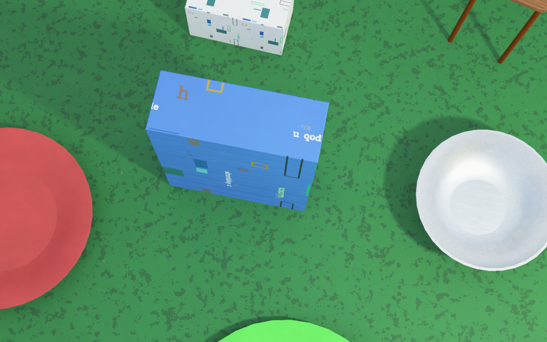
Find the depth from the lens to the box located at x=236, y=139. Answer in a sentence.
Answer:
Seen from the camera, the box located at x=236, y=139 lies at a depth of 736 mm.
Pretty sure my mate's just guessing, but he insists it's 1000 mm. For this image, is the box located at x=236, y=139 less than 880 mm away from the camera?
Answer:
yep
